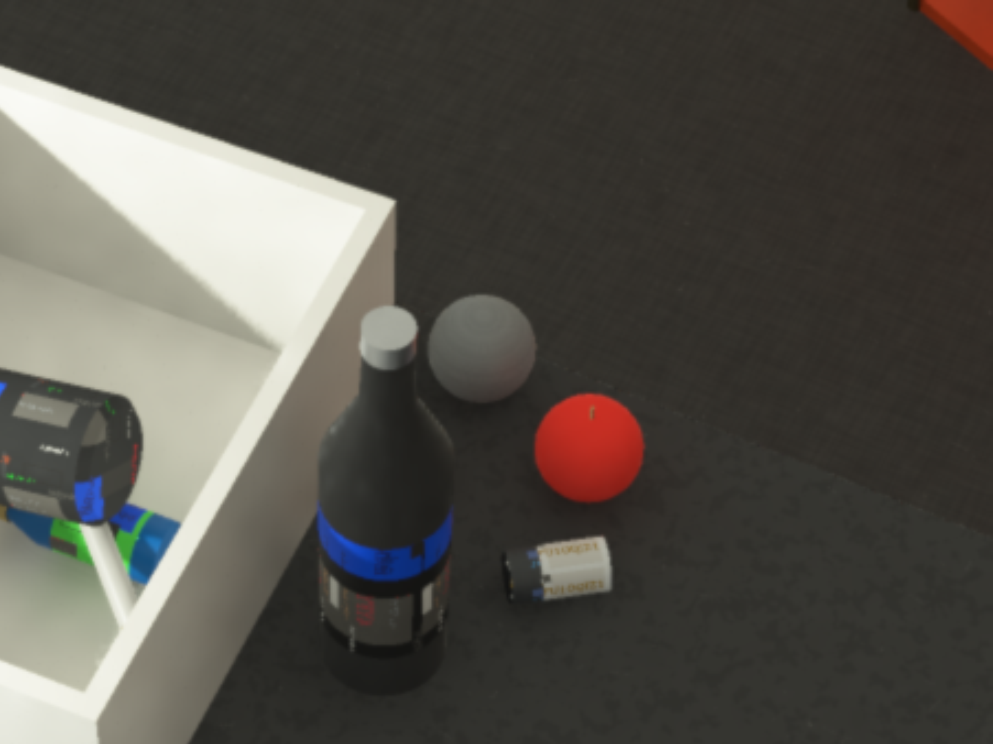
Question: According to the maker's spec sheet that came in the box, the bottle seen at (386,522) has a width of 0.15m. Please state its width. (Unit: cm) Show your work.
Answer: Actual size ≈ 15.0 cm (from the question)
Answer: 15.0 cm
